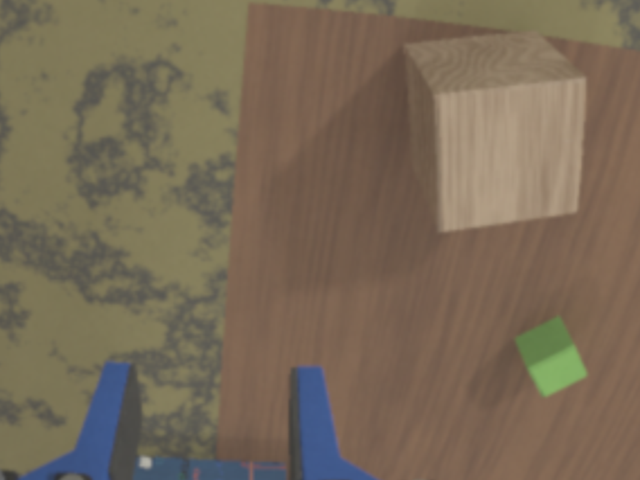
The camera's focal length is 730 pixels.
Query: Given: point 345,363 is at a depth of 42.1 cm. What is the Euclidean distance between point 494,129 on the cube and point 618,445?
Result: It comes to 32.9 cm.
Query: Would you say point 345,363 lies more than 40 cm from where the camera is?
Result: Yes.
